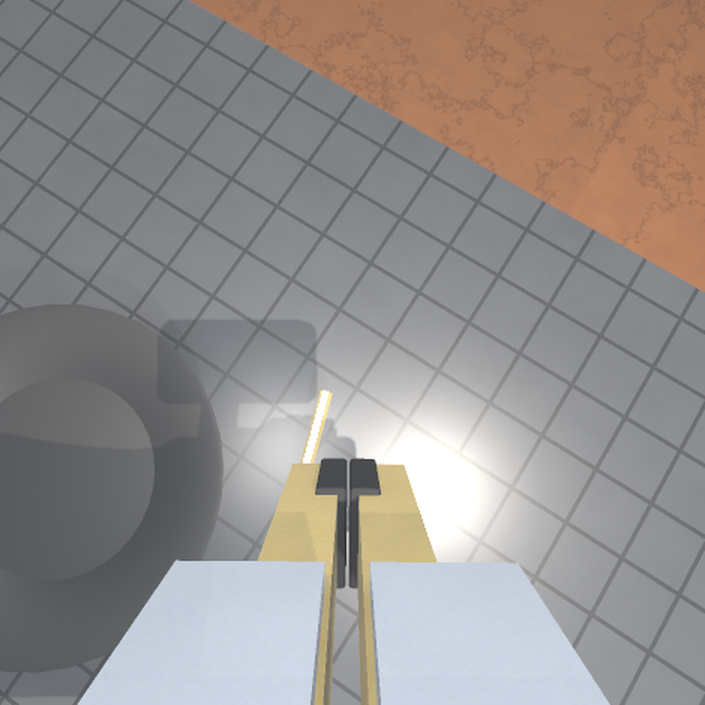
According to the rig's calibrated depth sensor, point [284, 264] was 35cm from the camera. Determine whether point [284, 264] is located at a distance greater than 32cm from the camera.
Yes.

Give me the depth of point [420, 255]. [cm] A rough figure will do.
Around 35cm.

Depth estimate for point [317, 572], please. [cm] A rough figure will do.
Around 8cm.

